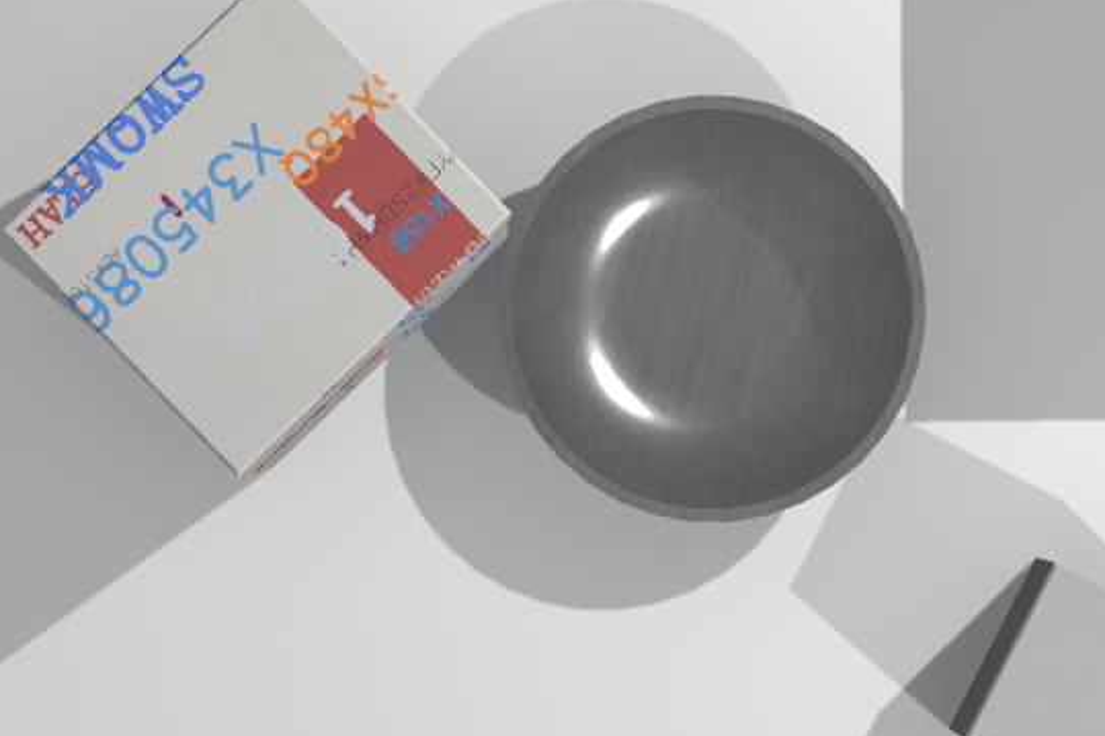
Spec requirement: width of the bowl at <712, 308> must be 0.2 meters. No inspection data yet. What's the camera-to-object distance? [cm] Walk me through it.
Actual size ≈ 9.5 cm
Opposite edges: (499, 309), (923, 309)
Size in the image = 923 - 499 = 424 px
Focal length ≈ 5860 px
Depth = focal length · actual size / size in the image = 5860 · 9.5 / 424 = 131.3 cm
